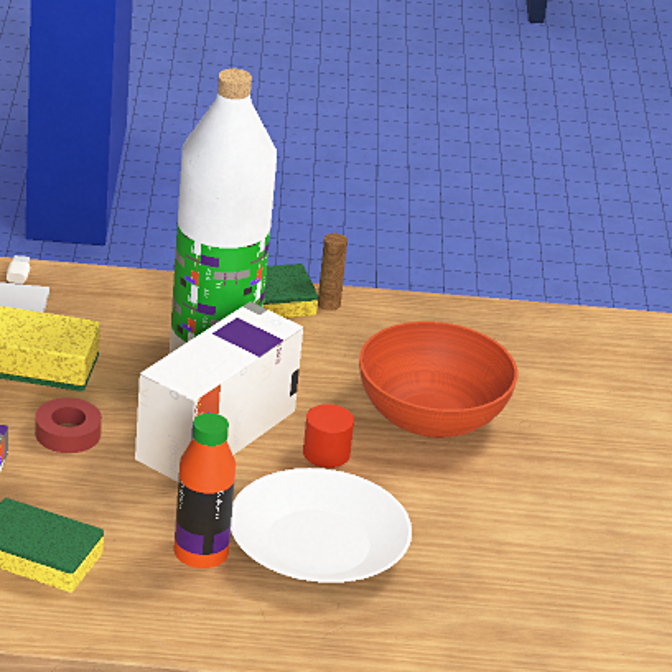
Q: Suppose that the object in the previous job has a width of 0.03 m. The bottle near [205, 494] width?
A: Looks like 0.05 m.
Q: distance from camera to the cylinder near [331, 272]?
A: Somewhere near 2.46 m.
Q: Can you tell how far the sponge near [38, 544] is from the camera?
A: 2.11 m or so.
